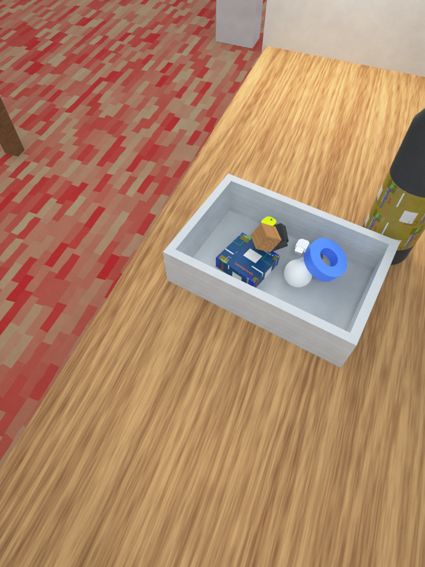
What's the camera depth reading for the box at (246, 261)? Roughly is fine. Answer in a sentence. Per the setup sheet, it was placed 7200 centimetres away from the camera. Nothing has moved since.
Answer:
Roughly 65 centimetres. The 7200 centimetres figure must have the wrong number or unit.
